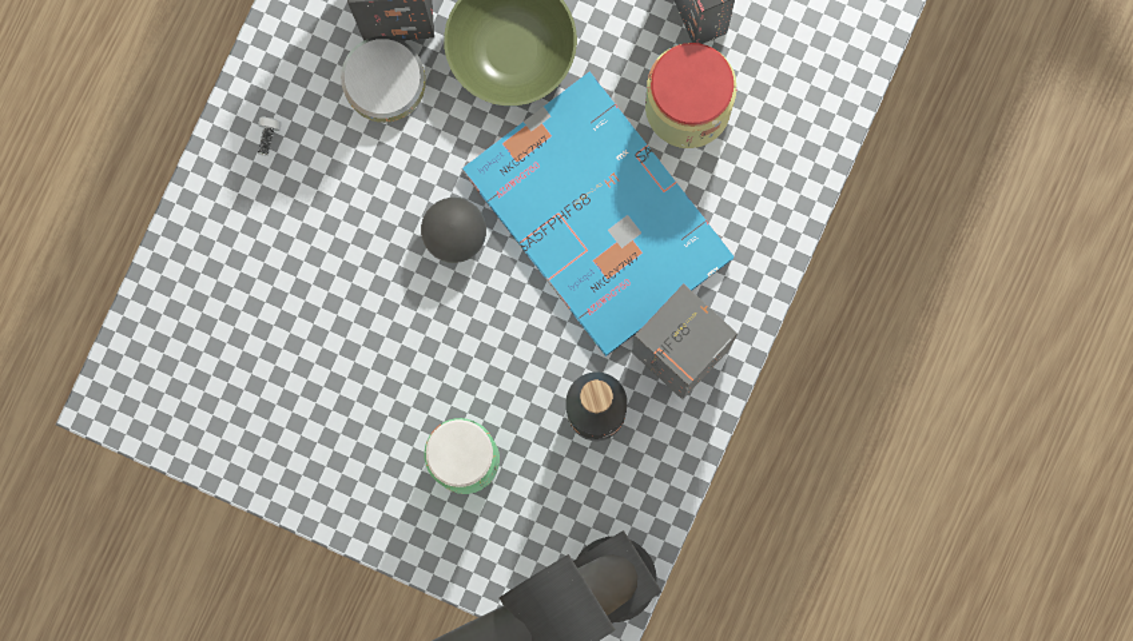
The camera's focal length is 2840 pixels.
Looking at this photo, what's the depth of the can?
About 2.89 meters
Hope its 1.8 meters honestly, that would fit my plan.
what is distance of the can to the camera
About 2.89 meters
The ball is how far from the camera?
About 2.85 meters
